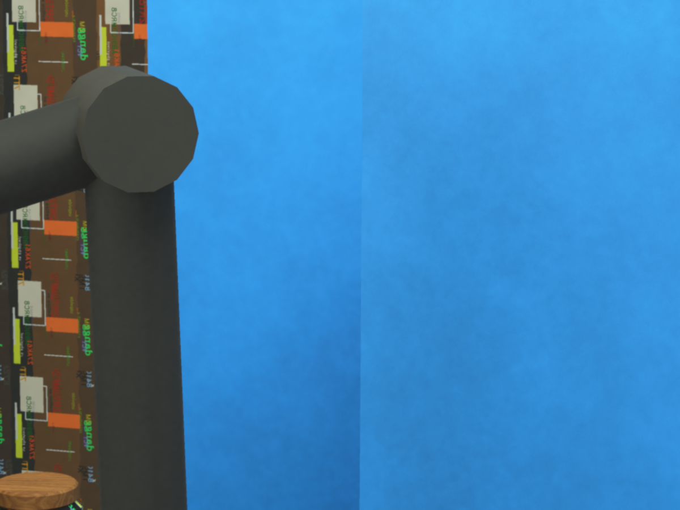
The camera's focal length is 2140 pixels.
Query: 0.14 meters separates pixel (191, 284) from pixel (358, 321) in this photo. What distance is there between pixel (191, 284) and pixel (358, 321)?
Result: The Euclidean distance from pixel (191, 284) to pixel (358, 321) measures 0.14 meters.
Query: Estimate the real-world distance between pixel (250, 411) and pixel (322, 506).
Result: Taking depth into account, pixel (250, 411) and pixel (322, 506) are 0.096 meters apart.
